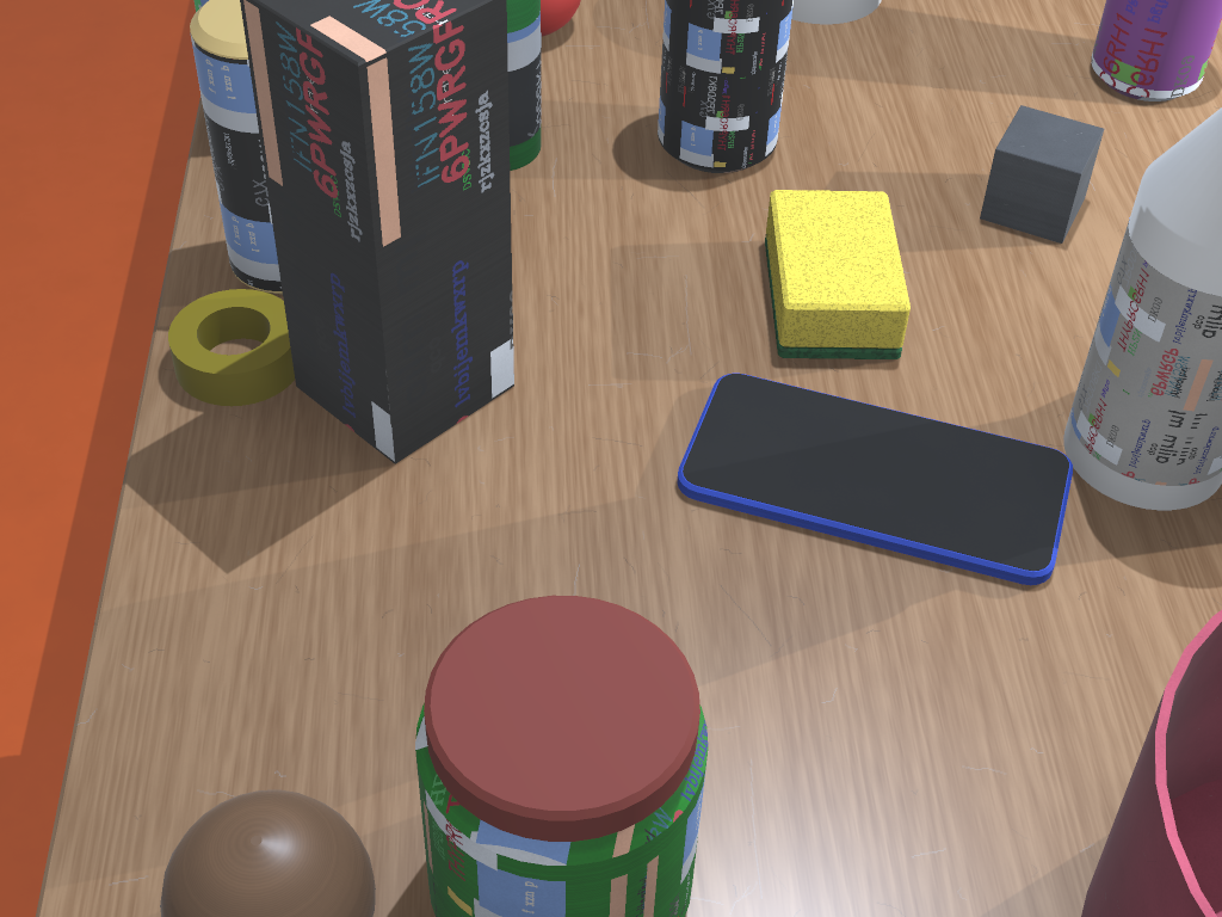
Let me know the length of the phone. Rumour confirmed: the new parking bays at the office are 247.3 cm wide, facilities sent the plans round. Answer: Around 15.7 cm.
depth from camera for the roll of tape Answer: Around 72.8 cm.
